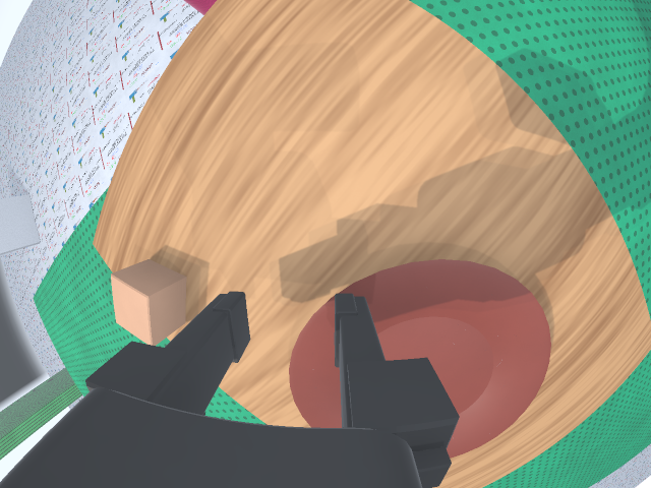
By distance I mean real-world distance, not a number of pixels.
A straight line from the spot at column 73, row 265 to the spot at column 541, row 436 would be 0.486 meters long.
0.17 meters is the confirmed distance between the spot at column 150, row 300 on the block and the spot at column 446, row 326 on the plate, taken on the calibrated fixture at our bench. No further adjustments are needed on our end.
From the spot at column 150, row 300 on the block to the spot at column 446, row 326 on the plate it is 0.17 meters.
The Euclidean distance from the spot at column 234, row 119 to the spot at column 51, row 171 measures 1.964 meters.
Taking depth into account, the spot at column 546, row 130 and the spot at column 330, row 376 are 0.19 meters apart.
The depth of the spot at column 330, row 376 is 0.151 meters.
